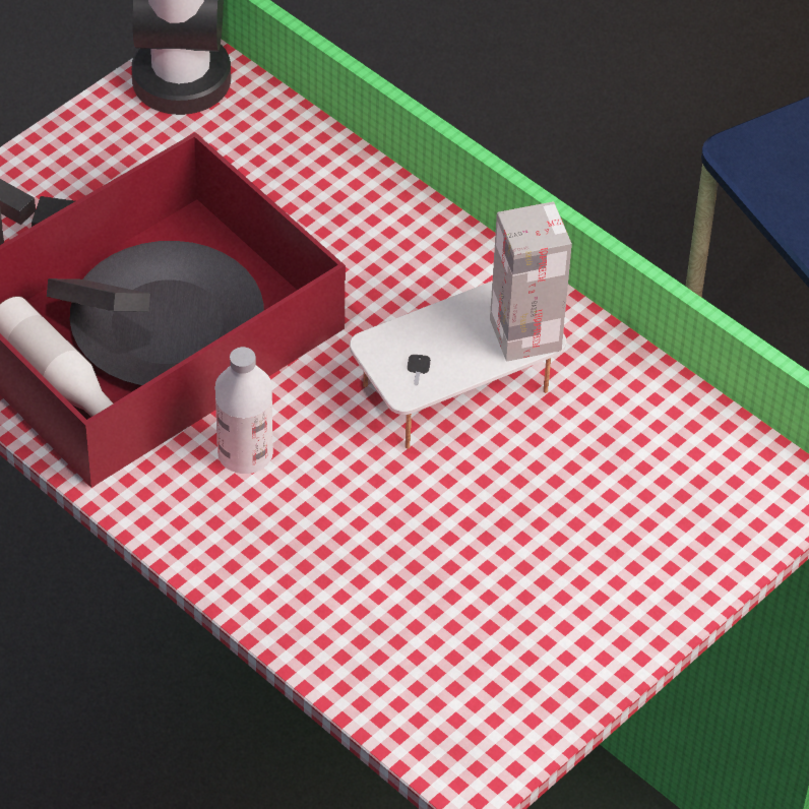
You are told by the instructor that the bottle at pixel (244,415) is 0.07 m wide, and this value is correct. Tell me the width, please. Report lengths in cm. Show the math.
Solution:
Physical size = 7.0 cm (given)
So the width is 7.0 cm.
